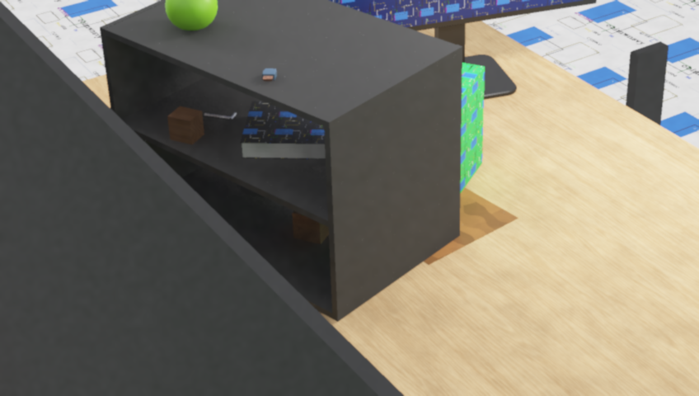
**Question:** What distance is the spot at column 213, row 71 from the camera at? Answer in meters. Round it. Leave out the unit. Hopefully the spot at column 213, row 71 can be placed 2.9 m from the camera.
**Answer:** 2.1

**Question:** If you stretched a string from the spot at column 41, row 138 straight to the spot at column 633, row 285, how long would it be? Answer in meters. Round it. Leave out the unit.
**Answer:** 0.9

